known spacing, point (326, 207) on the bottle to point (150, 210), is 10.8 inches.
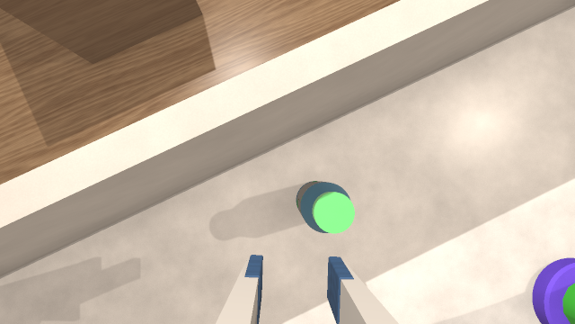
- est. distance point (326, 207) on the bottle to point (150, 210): 10.8 inches
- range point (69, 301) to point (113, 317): 2.5 inches
